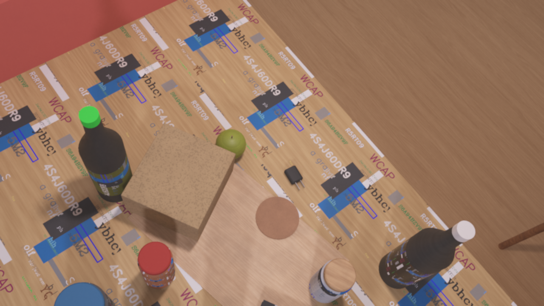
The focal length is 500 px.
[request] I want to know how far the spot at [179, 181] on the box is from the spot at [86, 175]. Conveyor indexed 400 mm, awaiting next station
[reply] 220 mm.
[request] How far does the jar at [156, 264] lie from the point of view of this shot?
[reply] 853 mm.
